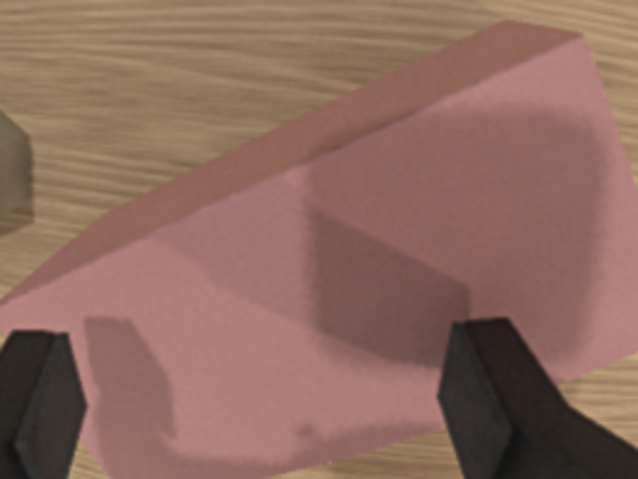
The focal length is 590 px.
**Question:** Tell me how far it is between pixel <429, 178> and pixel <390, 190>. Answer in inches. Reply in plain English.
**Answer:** The Euclidean distance from pixel <429, 178> to pixel <390, 190> measures 0.3 inches.

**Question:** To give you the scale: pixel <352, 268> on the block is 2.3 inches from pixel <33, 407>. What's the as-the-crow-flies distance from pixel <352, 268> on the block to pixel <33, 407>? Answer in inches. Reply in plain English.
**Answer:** A string stretched from pixel <352, 268> on the block to pixel <33, 407> would measure 2.3 inches.

